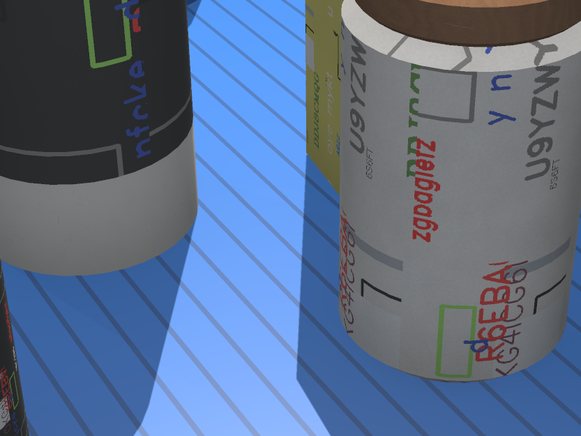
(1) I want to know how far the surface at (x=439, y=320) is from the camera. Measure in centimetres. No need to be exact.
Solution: Approx. 43 centimeters.
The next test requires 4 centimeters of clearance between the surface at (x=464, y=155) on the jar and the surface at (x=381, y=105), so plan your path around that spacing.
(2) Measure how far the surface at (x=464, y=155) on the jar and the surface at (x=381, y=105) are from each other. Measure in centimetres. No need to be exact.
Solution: Approx. 3 centimeters.
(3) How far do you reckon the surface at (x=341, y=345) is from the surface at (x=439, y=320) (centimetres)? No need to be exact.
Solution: Approx. 5 centimeters.
